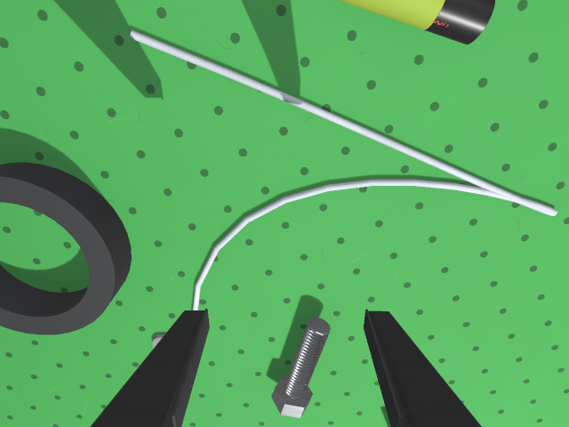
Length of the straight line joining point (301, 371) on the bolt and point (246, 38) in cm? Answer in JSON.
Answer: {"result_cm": 20.8}
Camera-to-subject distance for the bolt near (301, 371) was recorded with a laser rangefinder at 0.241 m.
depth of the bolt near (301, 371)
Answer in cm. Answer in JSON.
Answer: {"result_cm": 24.1}
